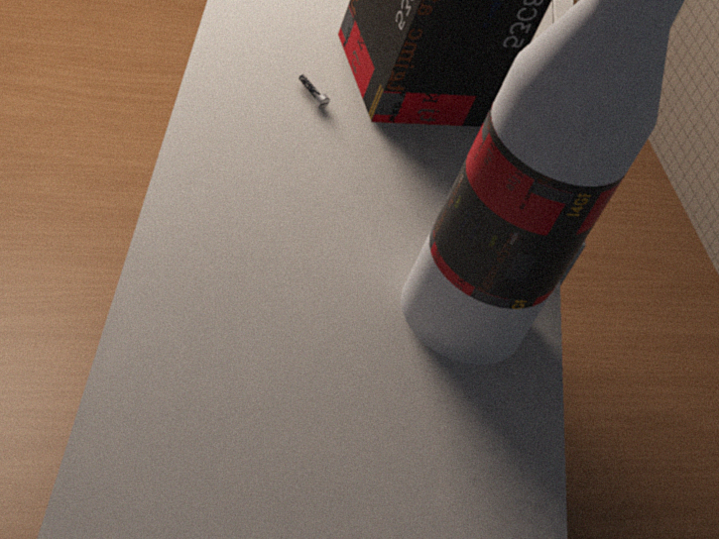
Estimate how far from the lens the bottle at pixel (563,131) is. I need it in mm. 486 millimeters
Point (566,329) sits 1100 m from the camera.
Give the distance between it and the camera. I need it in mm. I think there's been a mix-up: it looks like 1103 millimeters, not 1100 m.
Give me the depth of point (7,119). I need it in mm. 1072 millimeters
